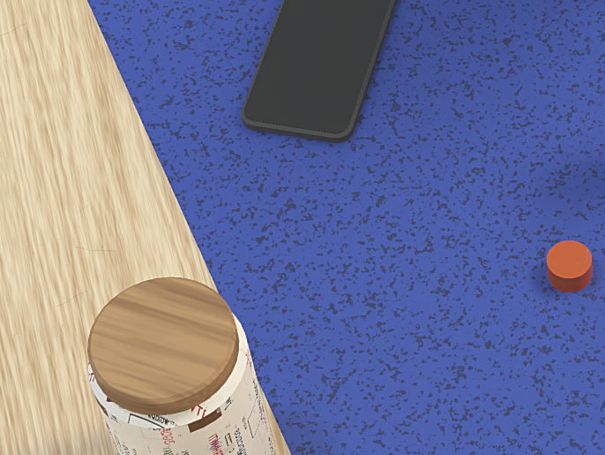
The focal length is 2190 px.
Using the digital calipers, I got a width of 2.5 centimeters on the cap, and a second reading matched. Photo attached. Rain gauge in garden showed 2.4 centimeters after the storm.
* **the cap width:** 2.5 centimeters
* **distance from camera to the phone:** 135.1 centimeters
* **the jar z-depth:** 107.1 centimeters
